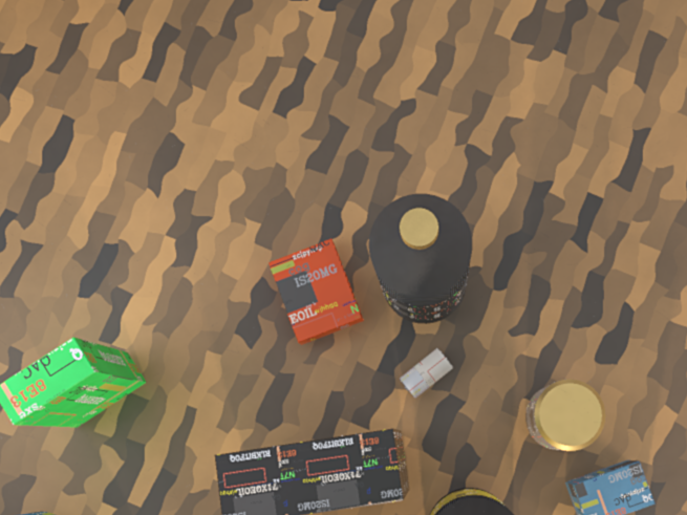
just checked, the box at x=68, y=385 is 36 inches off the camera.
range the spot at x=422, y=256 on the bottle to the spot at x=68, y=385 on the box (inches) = 12
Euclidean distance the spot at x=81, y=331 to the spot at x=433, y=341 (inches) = 12.9
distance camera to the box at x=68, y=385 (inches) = 36
